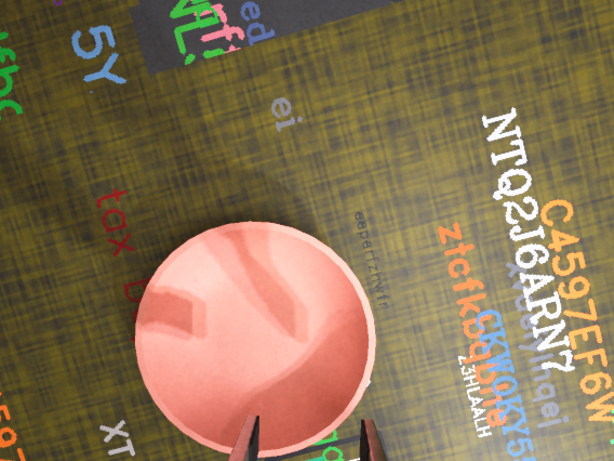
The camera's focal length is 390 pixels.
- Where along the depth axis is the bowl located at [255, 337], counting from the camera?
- Roughly 19 centimeters.
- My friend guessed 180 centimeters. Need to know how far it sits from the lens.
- The bowl located at [255, 337] sits about 19 centimeters away.
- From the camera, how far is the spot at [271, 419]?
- It's about 18 centimeters away.
